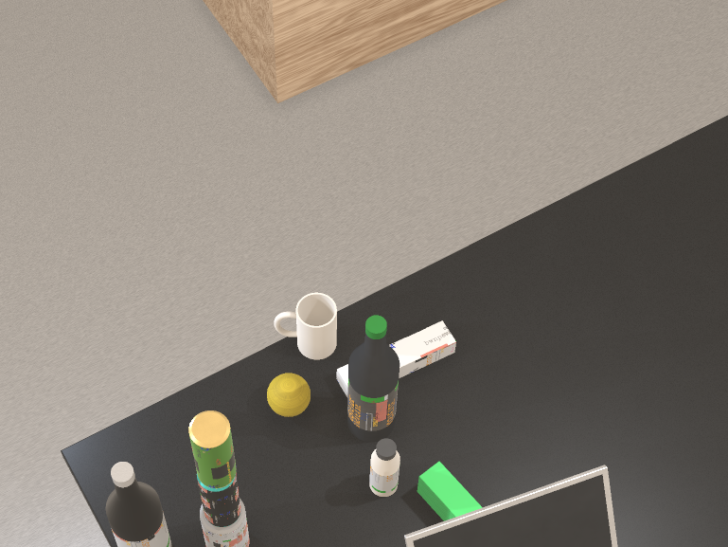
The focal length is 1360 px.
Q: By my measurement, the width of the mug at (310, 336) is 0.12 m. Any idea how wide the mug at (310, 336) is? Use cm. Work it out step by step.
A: True size = 12.0 cm (from the question)
So the width is 12.0 cm.
